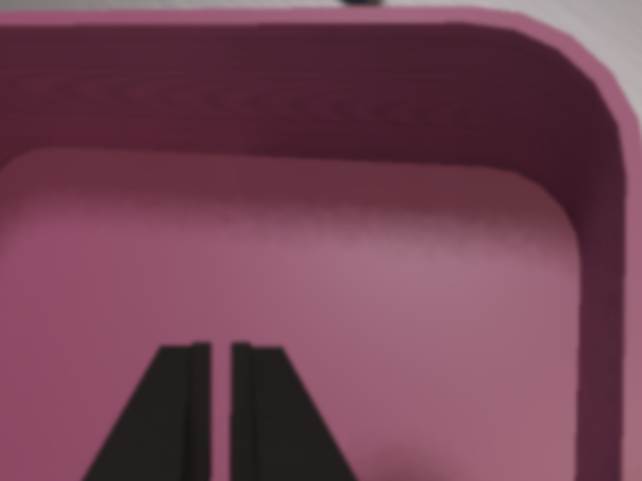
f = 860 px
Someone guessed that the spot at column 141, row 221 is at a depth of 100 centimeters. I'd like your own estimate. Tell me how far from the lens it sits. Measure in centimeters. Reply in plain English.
Close to 19 centimeters.
